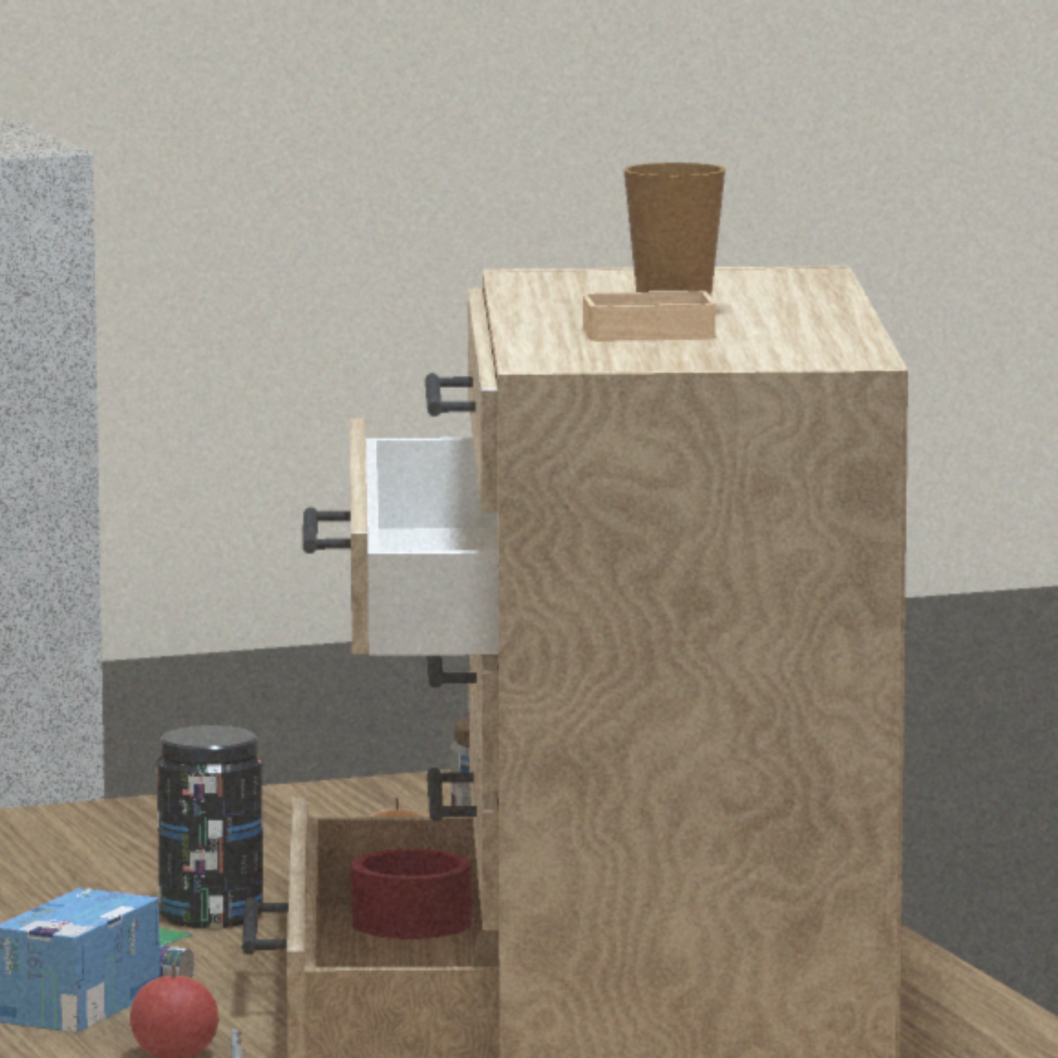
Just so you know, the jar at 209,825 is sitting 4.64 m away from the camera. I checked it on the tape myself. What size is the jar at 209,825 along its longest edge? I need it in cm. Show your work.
Distance from the camera ≈ 464.0 cm (given)
Edges: (210, 726), (210, 927)
Apparent size = 927 - 726 = 201 px
Focal length ≈ 5920 px
True size = distance from the camera * apparent size / focal length = 464.0 * 201 / 5920 = 15.8 cm
